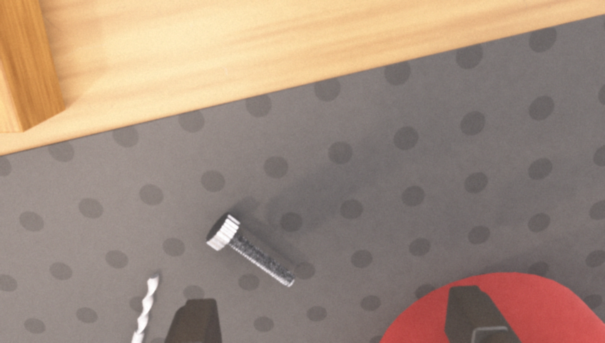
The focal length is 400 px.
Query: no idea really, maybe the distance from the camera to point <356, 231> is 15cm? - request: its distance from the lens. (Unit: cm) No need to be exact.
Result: 17
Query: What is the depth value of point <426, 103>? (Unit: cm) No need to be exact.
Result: 15
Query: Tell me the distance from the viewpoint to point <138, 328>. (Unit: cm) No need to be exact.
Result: 18
